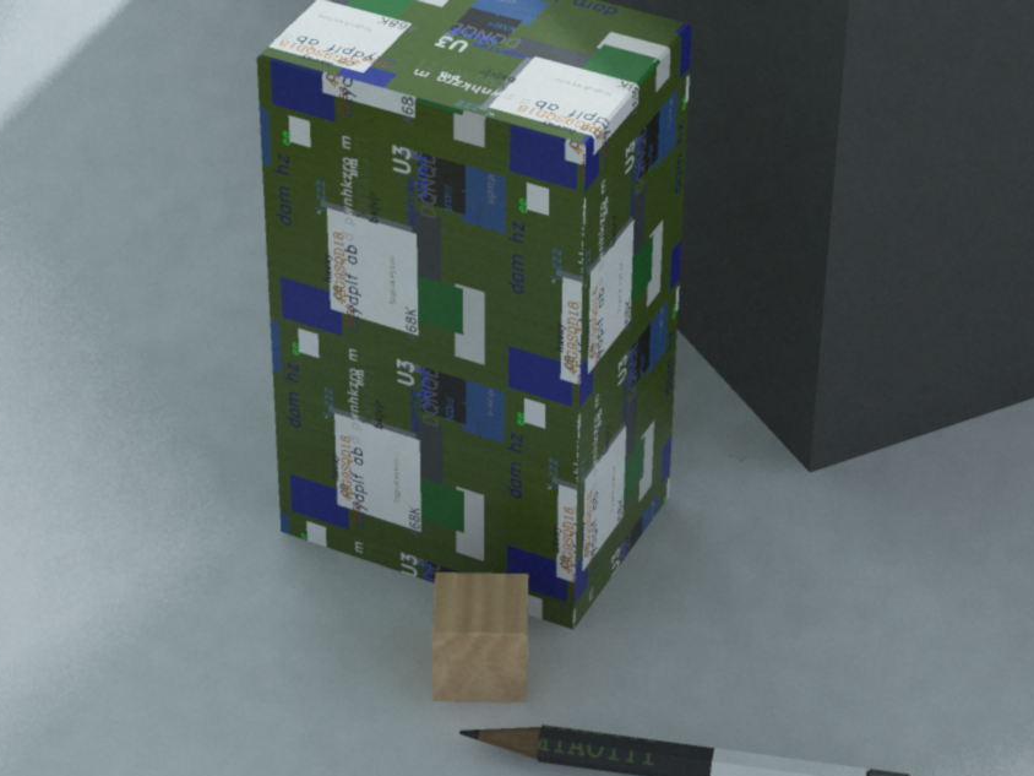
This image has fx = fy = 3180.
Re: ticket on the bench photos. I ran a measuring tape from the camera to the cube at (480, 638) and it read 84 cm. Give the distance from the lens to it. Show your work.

Depth ~ 84.0 cm (from the question)
So the depth is 84.0 cm.
